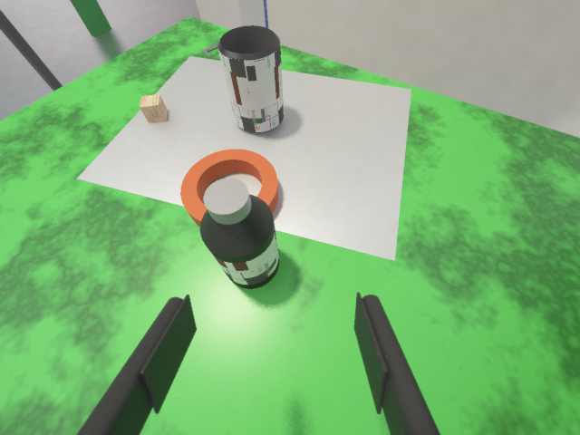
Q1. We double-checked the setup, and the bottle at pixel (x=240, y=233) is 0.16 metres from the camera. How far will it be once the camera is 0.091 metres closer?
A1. 0.069 metres

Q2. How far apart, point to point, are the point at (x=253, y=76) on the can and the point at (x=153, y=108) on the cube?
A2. 0.154 metres

